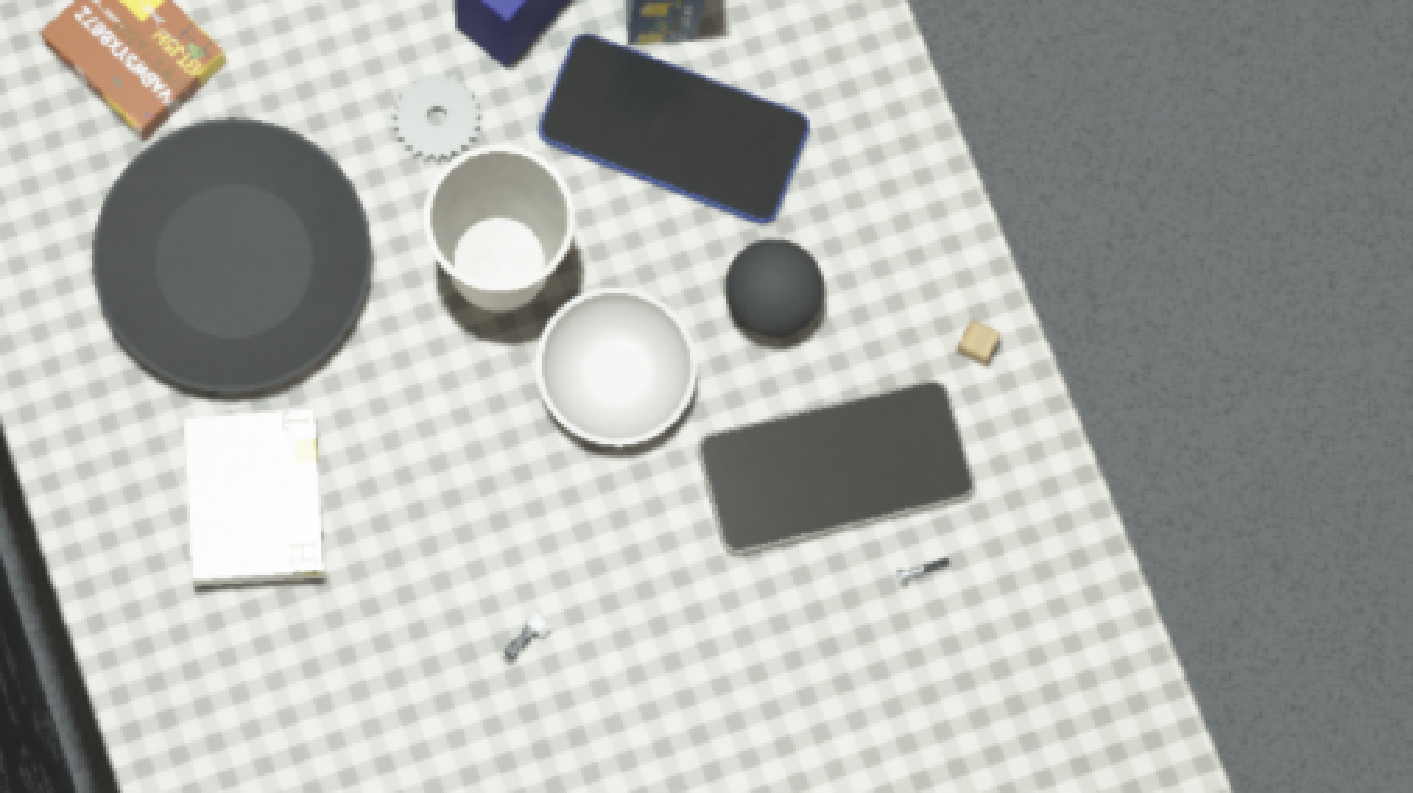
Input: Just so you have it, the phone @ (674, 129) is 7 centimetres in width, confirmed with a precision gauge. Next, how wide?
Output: 7 centimetres
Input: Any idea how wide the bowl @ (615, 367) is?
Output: 9 centimetres
